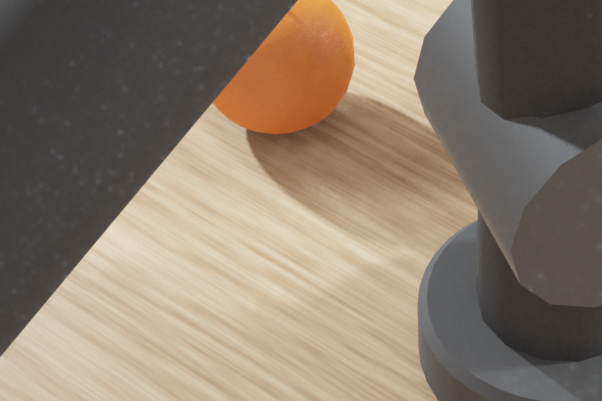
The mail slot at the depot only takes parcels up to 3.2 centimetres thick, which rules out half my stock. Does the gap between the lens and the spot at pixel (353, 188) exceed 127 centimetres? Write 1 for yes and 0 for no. 0
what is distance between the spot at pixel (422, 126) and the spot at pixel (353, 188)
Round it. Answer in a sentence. That's roughly 6 centimetres.
